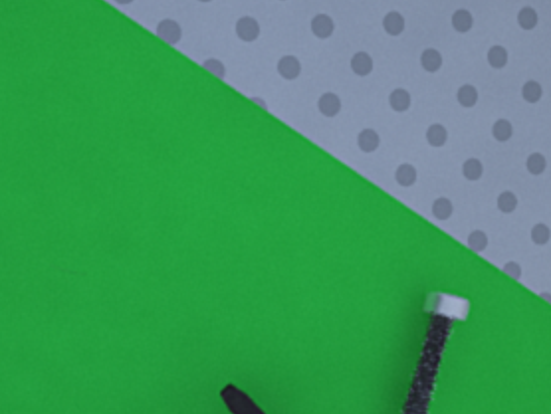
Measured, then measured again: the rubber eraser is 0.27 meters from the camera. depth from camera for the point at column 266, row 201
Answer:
0.176 meters.
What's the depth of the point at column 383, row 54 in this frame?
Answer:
0.198 meters.
